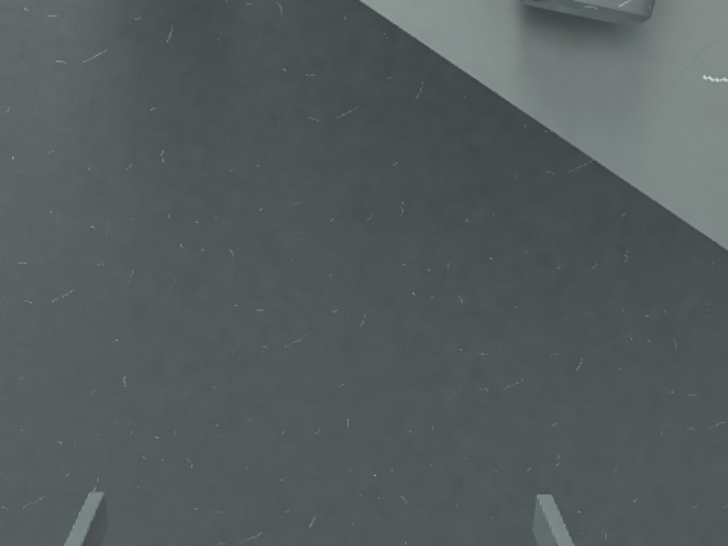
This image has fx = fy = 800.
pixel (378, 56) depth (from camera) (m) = 0.86
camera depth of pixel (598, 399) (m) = 0.998
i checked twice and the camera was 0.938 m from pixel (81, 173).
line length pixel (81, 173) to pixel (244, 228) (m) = 0.204
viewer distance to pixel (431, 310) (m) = 1.023
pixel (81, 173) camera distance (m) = 0.938
